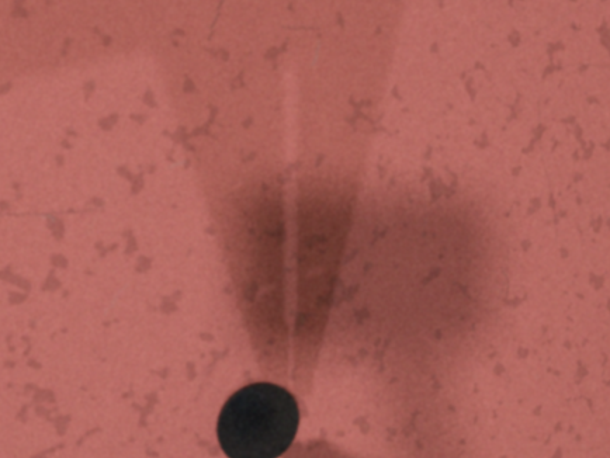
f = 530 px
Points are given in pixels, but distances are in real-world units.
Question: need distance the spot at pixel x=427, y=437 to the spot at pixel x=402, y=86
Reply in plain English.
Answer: 11 cm

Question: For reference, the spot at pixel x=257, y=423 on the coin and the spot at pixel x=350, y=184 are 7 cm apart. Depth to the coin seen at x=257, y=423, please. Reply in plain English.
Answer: 14 cm.

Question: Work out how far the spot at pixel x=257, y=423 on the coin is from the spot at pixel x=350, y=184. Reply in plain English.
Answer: No need to estimate: it's 7 cm.

